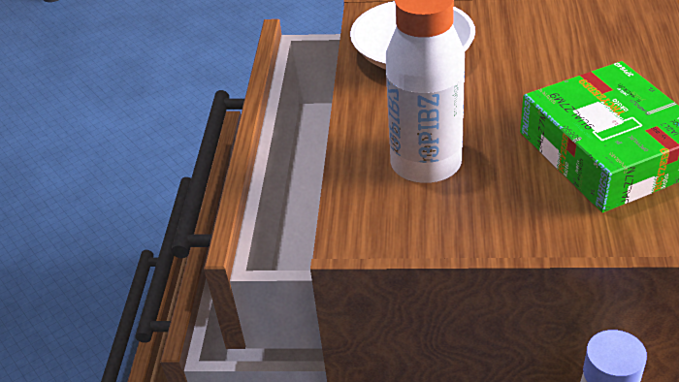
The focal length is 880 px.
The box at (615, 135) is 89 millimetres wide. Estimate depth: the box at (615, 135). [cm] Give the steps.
Real span = 8.9 cm (given)
Edges: (563, 80), (669, 184)
Span in the image = sqrt((669 - 563)**2 + (184 - 80)**2) = 148 px
Depth = focal length * real span / span in the image = 880 * 8.9 / 148 = 52.9 cm
